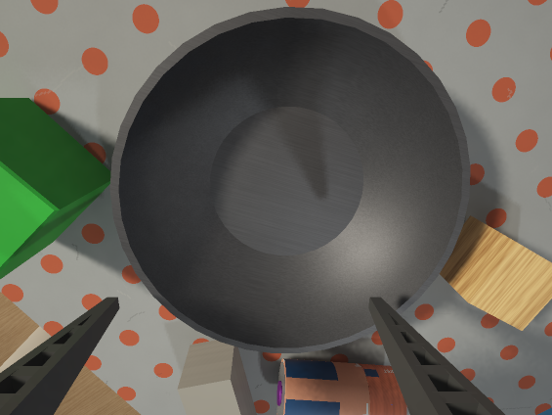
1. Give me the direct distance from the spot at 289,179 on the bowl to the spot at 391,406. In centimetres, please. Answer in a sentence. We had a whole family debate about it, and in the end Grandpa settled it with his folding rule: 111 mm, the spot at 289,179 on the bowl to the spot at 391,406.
It comes to 11.1cm.
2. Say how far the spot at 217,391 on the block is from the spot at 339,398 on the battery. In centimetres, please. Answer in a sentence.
I get 5.4cm.
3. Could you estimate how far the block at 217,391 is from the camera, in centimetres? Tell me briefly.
Depth: 14.4cm.
